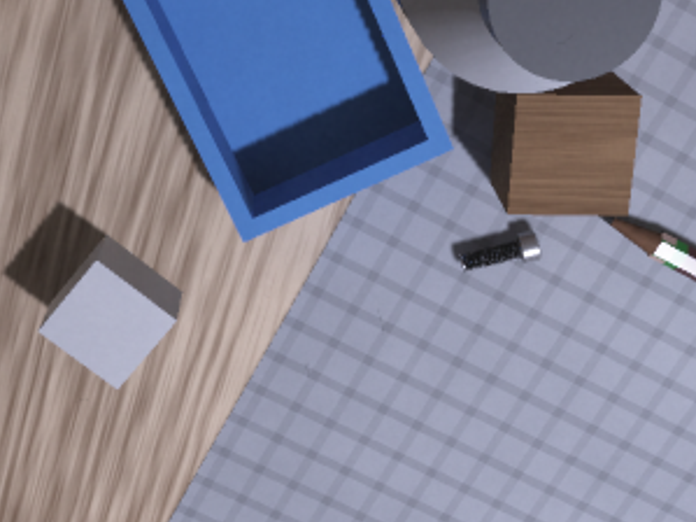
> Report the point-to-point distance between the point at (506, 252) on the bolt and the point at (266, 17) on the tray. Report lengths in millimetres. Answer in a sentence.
The Euclidean distance from the point at (506, 252) on the bolt to the point at (266, 17) on the tray measures 98 mm.
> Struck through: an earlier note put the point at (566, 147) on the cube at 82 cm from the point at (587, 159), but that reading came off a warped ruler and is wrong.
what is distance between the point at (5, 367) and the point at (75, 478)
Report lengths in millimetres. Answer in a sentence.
The vector from the point at (5, 367) to the point at (75, 478) has a length of 44 mm.
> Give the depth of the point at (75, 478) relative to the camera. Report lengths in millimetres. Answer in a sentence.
The distance between the lens and the point at (75, 478) is 422 mm.
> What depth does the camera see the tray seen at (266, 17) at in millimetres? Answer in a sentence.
The camera is separated from the tray seen at (266, 17) by 374 mm.
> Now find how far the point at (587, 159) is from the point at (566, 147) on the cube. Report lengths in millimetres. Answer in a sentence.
The straight-line distance between the point at (566, 147) on the cube and the point at (587, 159) is 7 mm.
